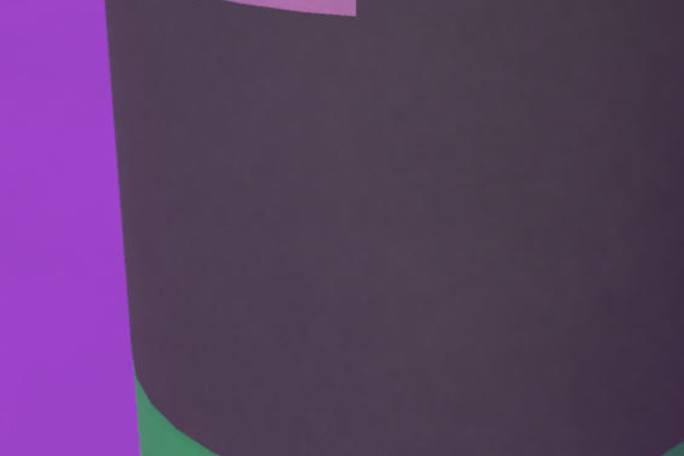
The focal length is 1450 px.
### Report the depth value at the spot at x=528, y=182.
about 122 millimeters

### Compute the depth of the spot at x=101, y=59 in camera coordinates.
about 308 millimeters

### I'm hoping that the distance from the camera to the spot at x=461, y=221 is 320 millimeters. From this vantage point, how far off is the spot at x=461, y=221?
about 123 millimeters

